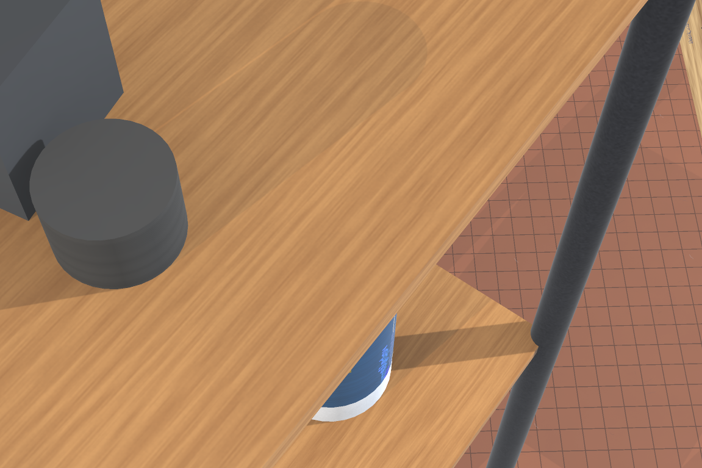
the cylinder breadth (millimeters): 29
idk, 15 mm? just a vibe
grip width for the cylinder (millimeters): 29
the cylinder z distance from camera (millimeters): 232
